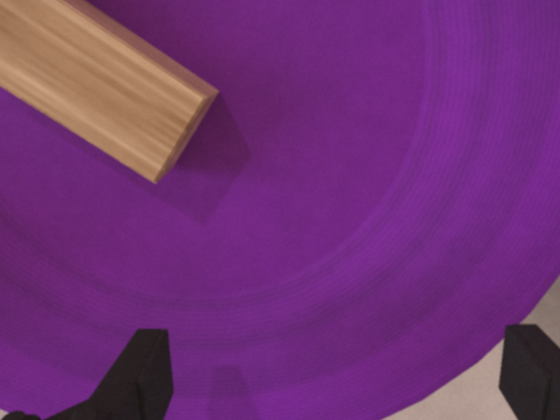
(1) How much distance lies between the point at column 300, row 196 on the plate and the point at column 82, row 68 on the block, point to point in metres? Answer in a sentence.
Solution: The straight-line distance between the point at column 300, row 196 on the plate and the point at column 82, row 68 on the block is 0.076 m.
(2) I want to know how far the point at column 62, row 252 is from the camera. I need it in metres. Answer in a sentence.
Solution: The camera depth at the point at column 62, row 252 is 0.187 m.
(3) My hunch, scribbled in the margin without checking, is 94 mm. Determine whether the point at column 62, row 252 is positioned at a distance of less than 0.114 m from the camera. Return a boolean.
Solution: false
